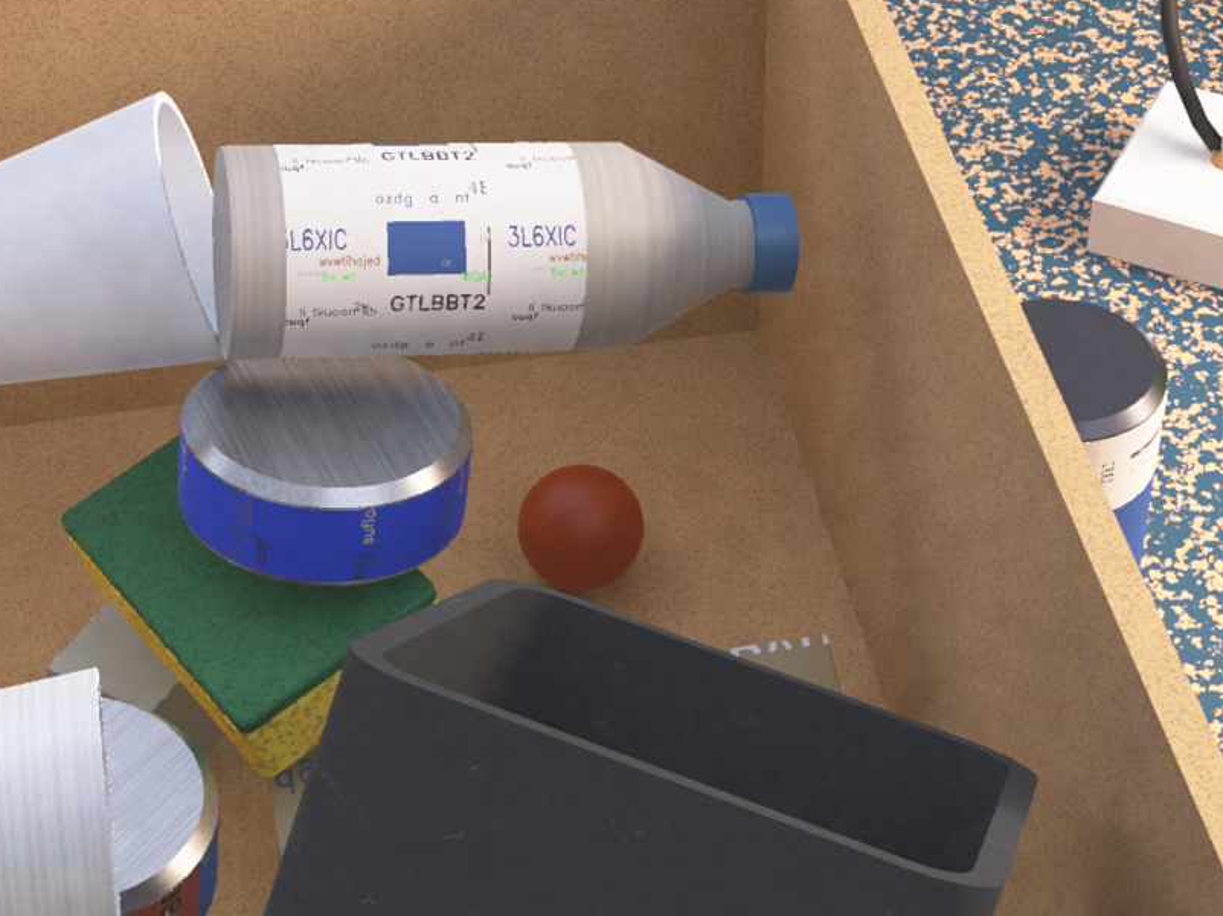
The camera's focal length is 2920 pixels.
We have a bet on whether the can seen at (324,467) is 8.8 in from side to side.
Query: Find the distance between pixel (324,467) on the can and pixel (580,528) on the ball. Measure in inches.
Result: 6.2
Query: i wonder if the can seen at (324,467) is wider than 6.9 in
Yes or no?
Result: no
